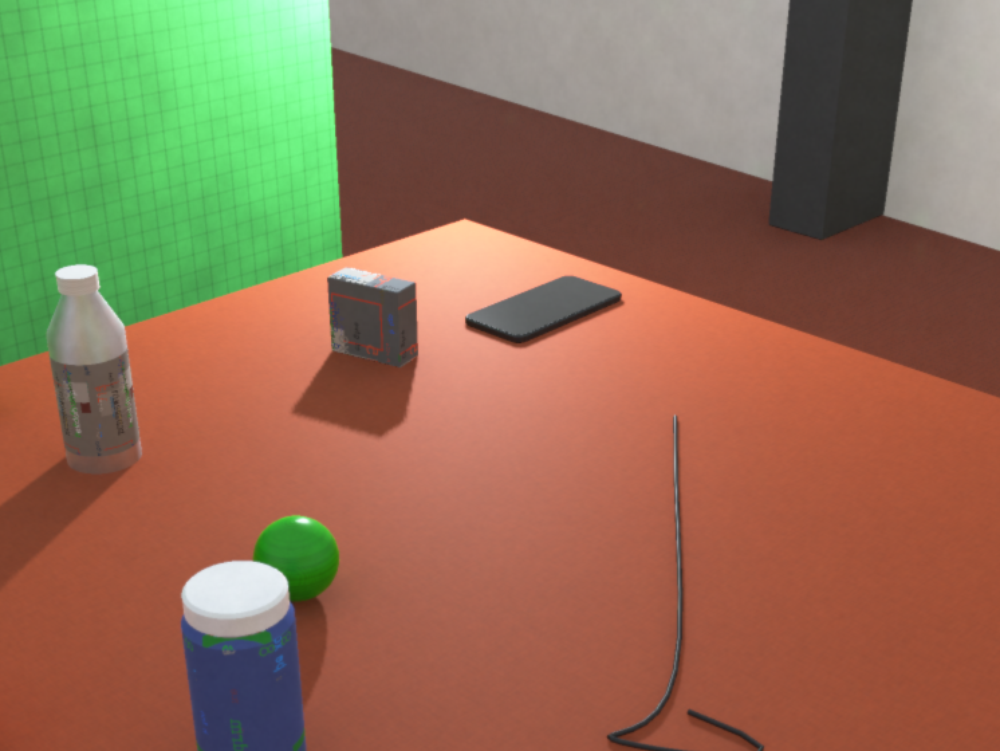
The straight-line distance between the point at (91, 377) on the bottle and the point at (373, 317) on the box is 290 millimeters.
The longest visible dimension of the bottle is 162 millimeters.
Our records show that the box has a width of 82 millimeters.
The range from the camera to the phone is 1421 millimeters.
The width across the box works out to 82 millimeters.
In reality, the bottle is 57 millimeters wide.
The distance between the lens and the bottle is 1100 millimeters.
